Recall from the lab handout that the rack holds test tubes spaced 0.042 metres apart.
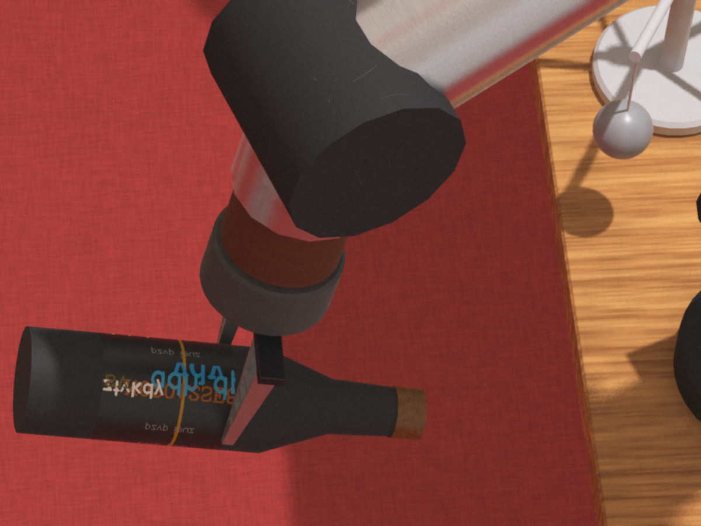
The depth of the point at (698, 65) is 2.22 metres.
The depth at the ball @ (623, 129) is 2.07 metres.
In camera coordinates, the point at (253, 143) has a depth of 1.61 metres.
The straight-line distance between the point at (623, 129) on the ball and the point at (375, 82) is 0.53 metres.
